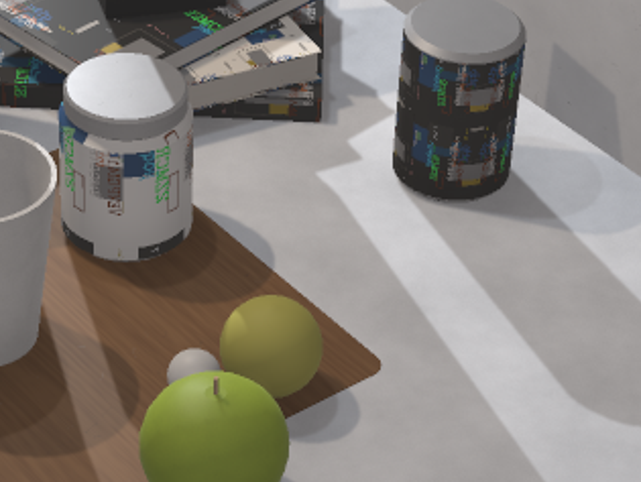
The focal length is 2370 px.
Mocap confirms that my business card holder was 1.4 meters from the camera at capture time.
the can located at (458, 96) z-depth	1.41 meters
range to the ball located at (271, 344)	1.28 meters
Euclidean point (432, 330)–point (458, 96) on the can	0.15 meters
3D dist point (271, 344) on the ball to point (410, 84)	0.23 meters
